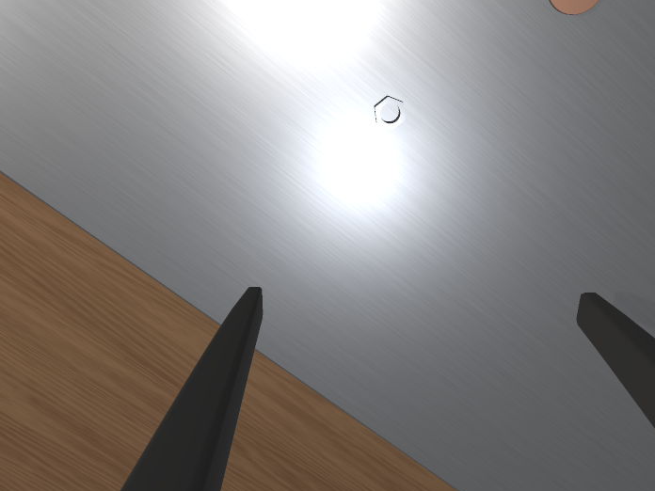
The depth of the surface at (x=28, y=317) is 1049 mm.
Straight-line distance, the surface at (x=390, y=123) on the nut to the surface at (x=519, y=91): 60 mm.
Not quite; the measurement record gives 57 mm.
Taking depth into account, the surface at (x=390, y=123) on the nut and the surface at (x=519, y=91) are 57 mm apart.
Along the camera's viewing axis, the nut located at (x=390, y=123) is 255 mm out.
